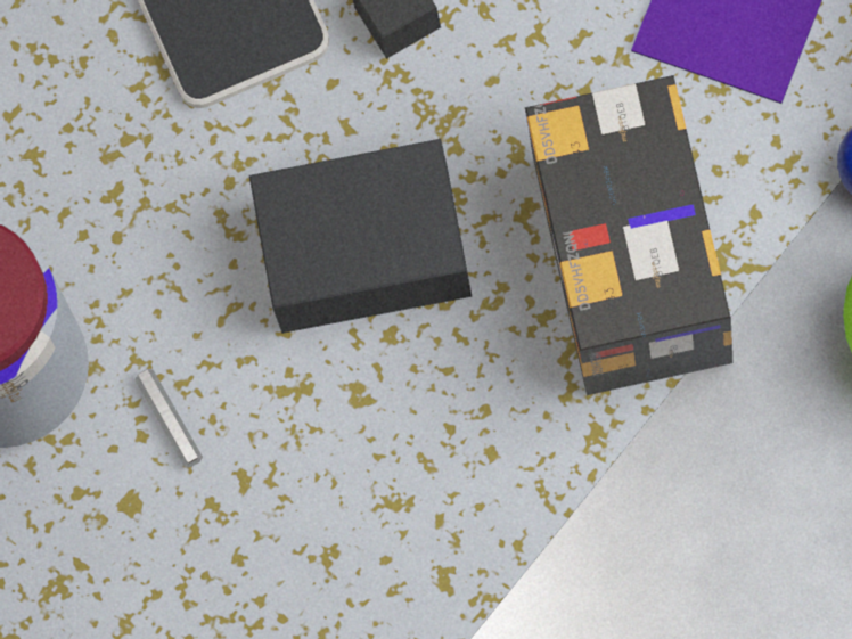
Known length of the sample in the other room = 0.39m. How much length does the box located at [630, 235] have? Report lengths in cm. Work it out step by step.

Depth ≈ 206.7 cm
Endpoints: (598, 91), (663, 378)
Size in pixels = √((663 - 598)² + (378 - 91)²) = 294 px
Focal length ≈ 4740 px
True size = depth · size in pixels / focal length = 206.7 · 294 / 4740 = 12.8 cm
